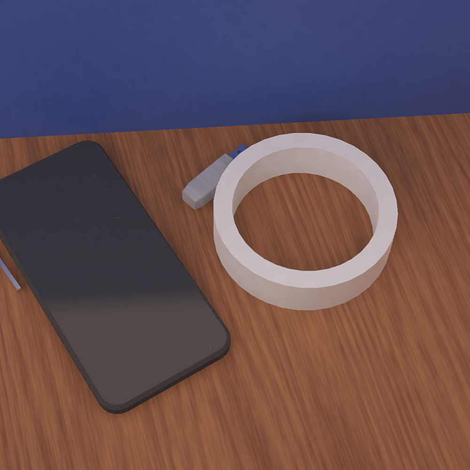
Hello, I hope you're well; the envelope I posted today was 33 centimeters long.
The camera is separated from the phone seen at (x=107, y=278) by 54.8 centimeters.
